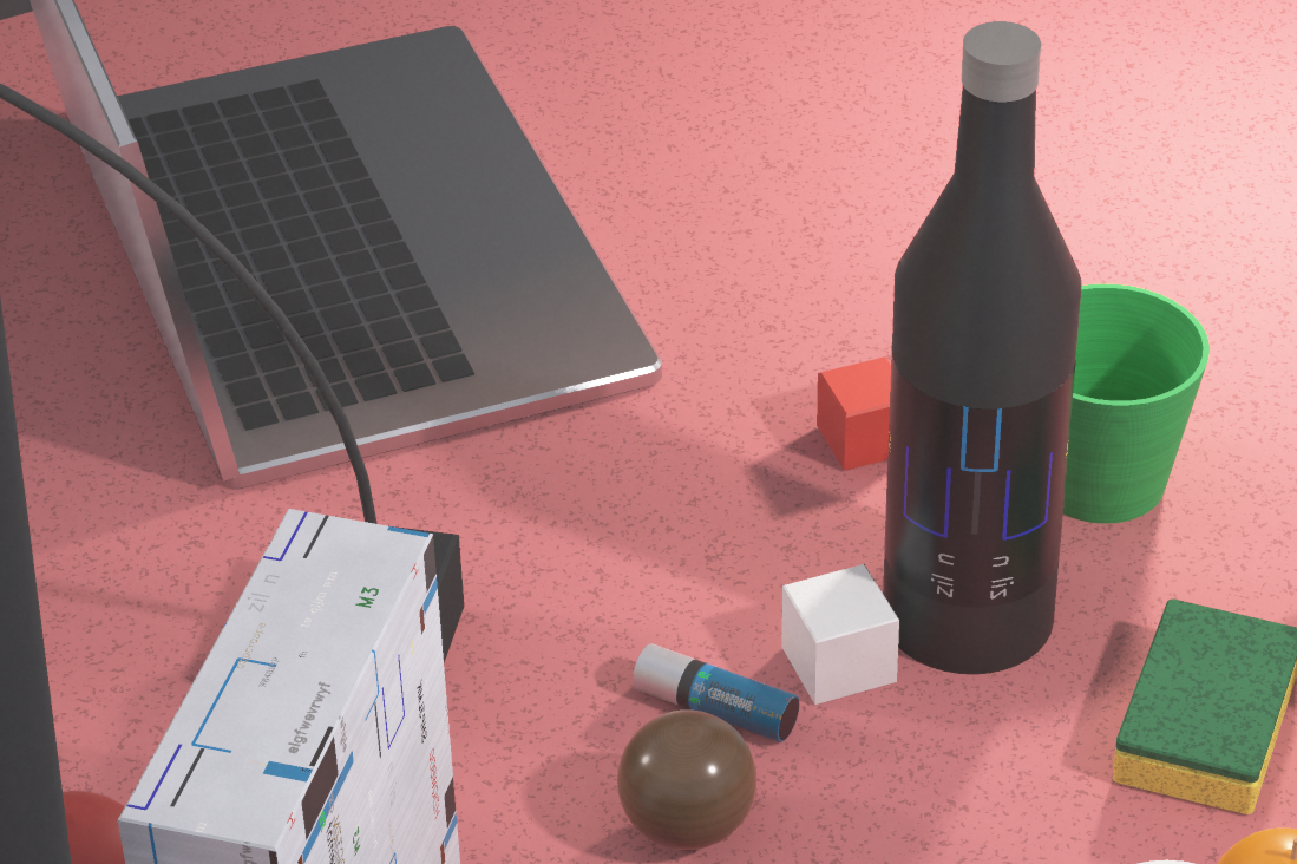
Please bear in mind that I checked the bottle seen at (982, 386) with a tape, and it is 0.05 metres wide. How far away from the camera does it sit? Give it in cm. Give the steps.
Physical size = 5.0 cm (given)
Edge pixels: (893, 344), (1075, 351)
Apparent size = sqrt((1075 - 893)^2 + (351 - 344)^2) = 182 px
Focal length: about 3330 px
Distance = focal length * physical size / apparent size = 3330 * 5.0 / 182 = 91.5 cm
